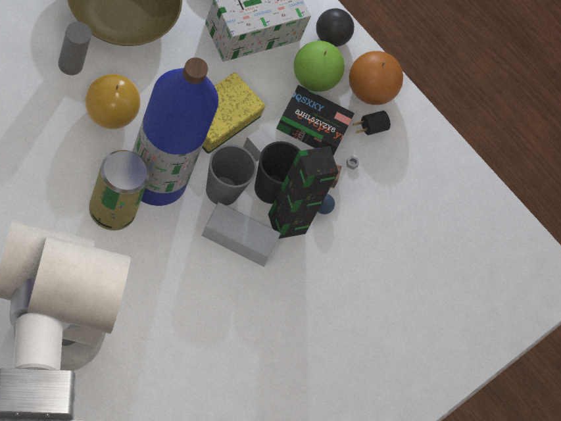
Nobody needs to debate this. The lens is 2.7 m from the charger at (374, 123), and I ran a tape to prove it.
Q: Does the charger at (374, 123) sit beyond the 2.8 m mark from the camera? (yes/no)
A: no
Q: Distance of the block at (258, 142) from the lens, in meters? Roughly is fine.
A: 2.6
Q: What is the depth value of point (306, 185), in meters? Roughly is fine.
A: 2.5
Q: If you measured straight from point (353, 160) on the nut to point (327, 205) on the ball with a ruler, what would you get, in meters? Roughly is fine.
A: 0.1
